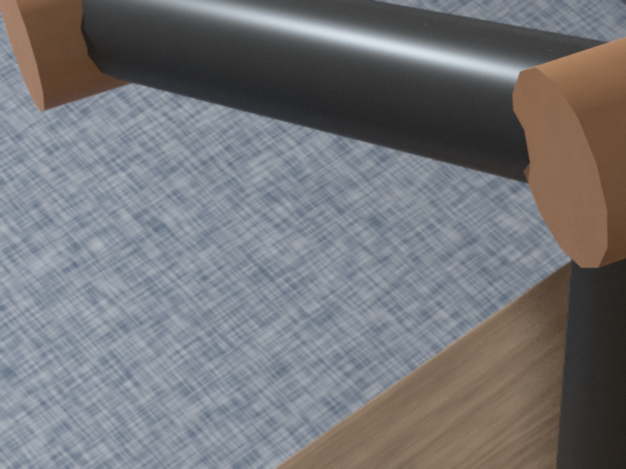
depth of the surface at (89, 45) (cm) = 106
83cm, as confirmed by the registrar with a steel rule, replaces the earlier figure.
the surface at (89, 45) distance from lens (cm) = 83
